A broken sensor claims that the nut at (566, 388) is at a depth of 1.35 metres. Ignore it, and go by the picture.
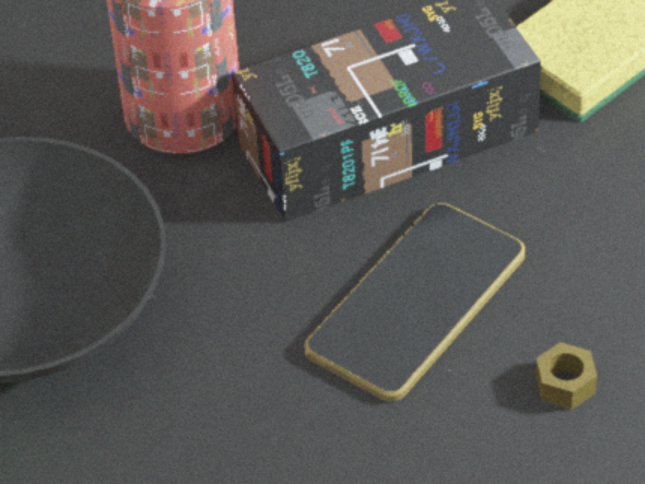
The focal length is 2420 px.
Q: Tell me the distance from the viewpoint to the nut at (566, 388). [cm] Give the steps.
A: True span ≈ 3.5 cm
Opposite edges: (535, 375), (596, 375)
Span in pixels = 596 - 535 = 61 px
Distance from the camera = focal length × true span / span in pixels = 2420 × 3.5 / 61 = 138.9 cm
